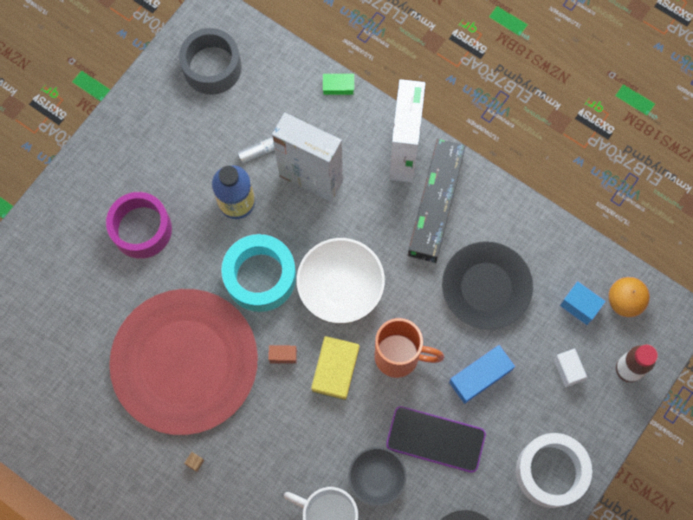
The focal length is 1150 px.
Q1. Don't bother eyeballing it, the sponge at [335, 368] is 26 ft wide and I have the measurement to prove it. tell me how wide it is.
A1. I think there's been a mix-up: it looks like 0.2 ft, not 26 ft.

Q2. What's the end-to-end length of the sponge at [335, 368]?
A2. 0.3 ft.

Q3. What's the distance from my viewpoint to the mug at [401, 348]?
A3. 5.9 ft.

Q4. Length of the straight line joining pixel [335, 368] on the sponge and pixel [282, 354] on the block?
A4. 0.3 ft.

